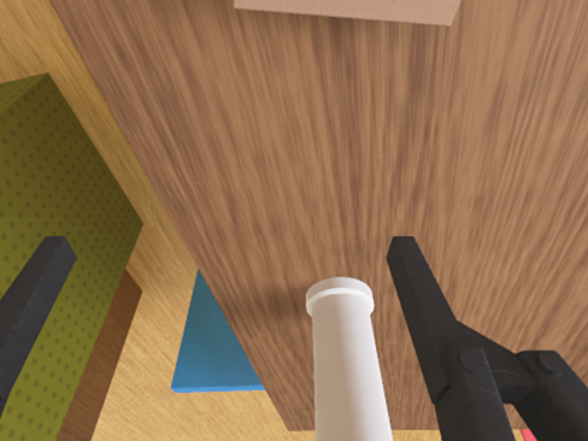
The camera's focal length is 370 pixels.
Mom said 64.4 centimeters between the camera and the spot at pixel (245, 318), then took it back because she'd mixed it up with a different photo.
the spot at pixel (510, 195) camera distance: 39.5 centimeters
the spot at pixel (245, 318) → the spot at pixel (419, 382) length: 37.4 centimeters
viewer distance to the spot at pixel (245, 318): 56.7 centimeters
